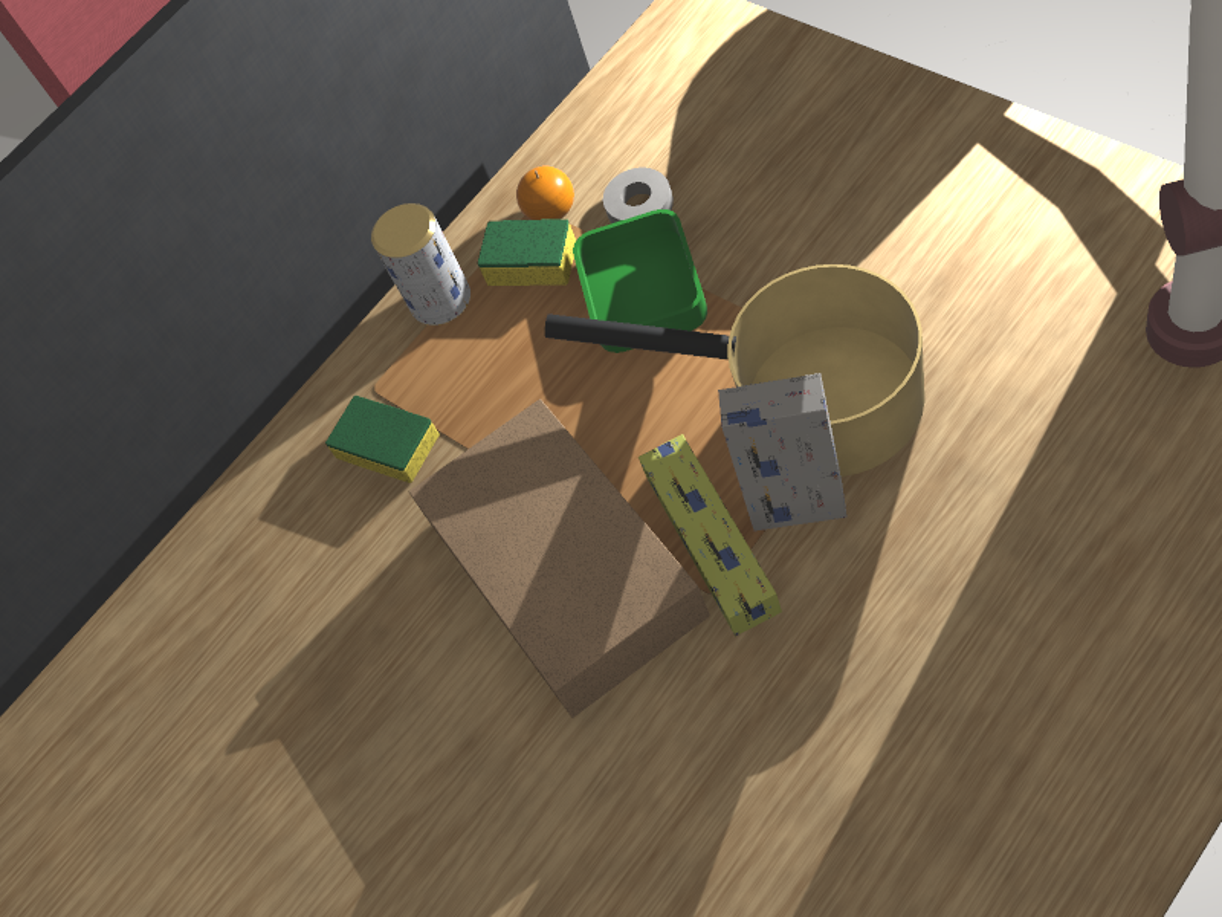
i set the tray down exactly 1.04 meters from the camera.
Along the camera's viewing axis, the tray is 1.04 meters out.
